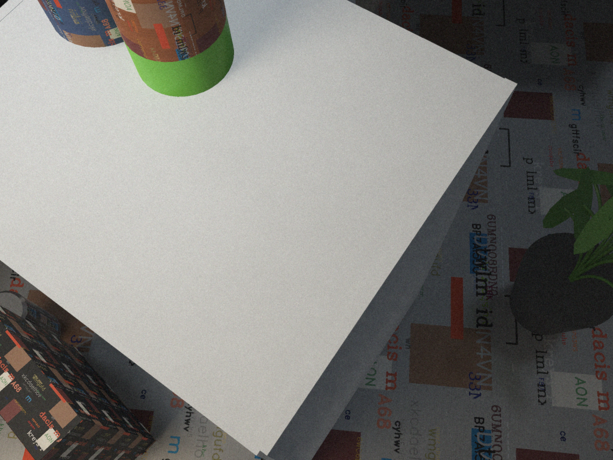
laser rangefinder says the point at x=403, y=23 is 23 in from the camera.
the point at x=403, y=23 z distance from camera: 23 in
